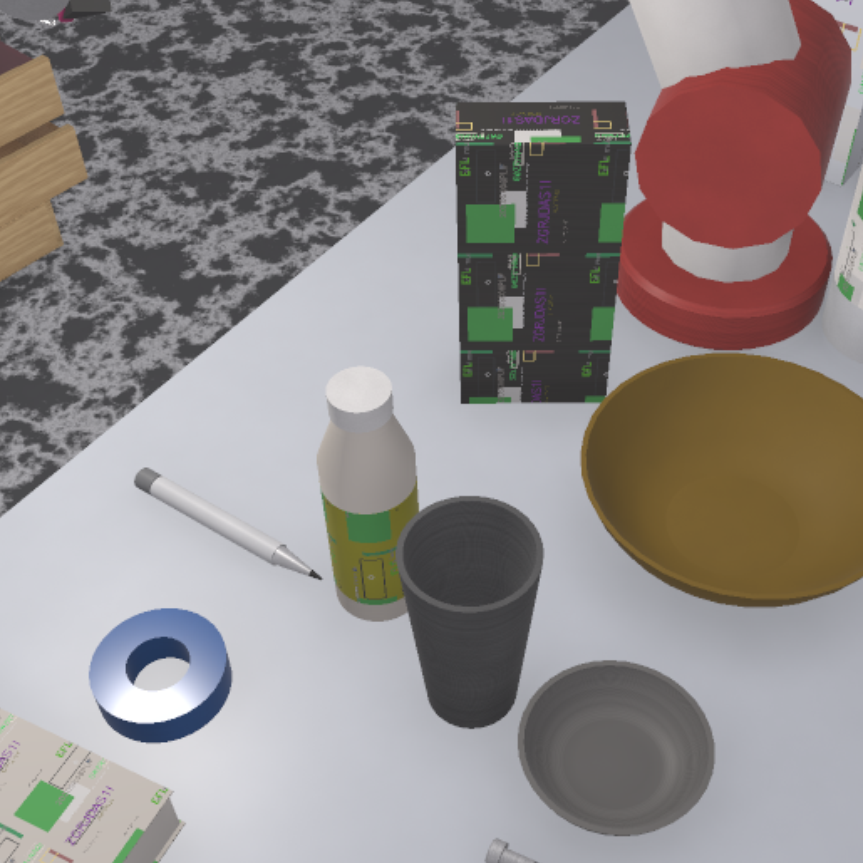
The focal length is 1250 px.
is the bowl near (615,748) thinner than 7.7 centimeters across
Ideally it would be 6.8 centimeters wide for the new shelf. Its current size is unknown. No.
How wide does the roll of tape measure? 6.7 centimeters.
